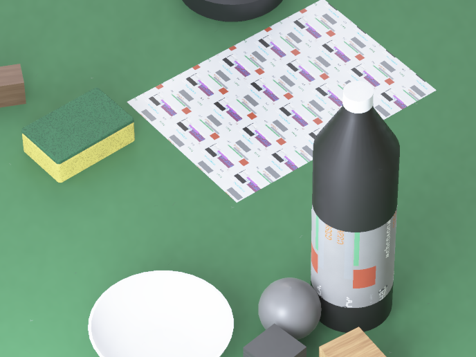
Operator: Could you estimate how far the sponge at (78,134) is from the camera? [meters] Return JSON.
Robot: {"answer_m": 2.74}
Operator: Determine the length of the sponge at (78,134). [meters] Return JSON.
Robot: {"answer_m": 0.12}
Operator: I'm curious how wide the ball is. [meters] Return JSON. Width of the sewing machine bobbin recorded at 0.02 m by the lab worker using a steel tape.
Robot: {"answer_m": 0.06}
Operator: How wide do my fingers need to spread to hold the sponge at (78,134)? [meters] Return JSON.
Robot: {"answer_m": 0.08}
